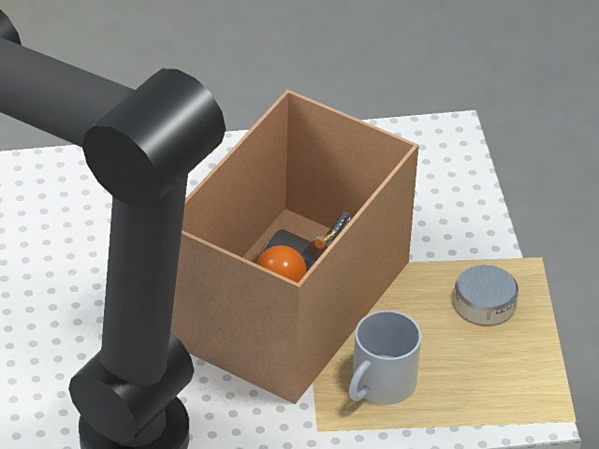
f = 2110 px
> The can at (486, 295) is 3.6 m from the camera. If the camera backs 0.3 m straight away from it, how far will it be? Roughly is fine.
3.9 m
